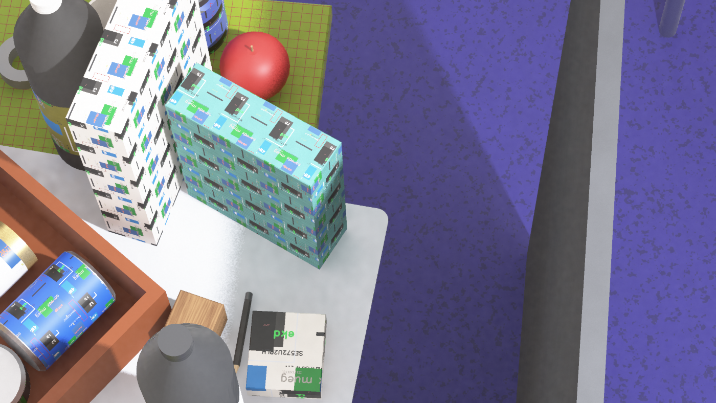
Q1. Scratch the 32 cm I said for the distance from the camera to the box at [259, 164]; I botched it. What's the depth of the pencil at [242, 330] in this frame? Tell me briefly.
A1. That's 189 cm.

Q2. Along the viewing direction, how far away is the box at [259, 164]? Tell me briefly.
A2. 176 cm or so.

